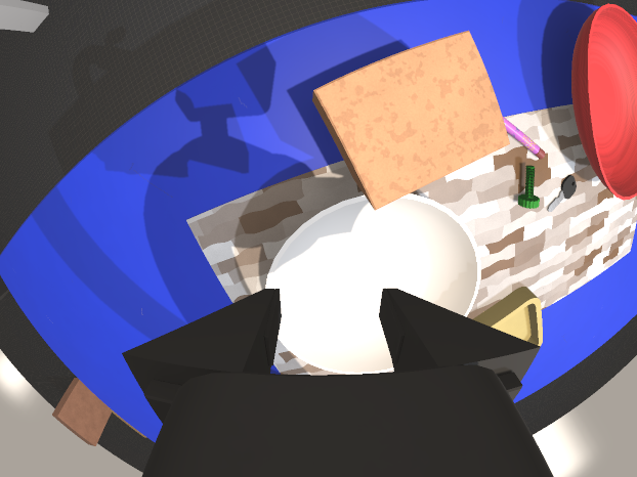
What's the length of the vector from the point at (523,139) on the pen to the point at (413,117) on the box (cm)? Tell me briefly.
Roughly 13.2 cm in a straight line.
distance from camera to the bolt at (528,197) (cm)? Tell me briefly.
Close to 17.5 cm.
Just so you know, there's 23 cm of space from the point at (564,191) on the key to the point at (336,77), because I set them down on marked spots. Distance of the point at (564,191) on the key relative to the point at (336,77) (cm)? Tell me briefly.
Straight line: 23 cm.
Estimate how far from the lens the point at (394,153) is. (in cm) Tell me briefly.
That's 11.1 cm.
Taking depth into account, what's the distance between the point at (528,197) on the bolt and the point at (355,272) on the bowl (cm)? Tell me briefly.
Straight line: 15.8 cm.
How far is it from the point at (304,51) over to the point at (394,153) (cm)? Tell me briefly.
I get 9.9 cm.
